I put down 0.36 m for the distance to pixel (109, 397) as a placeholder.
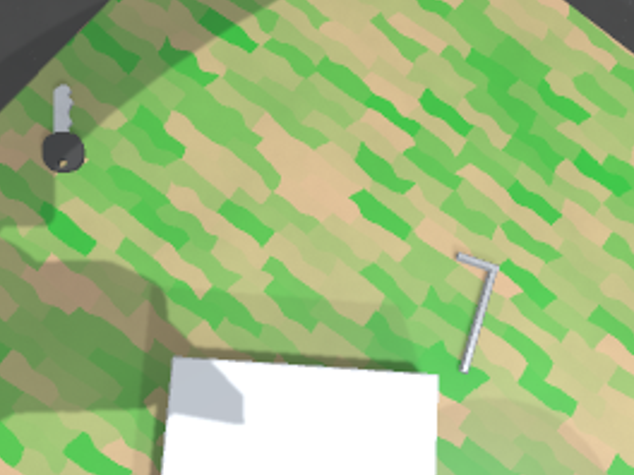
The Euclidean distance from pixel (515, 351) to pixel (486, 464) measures 0.055 m.
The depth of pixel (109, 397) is 0.307 m.
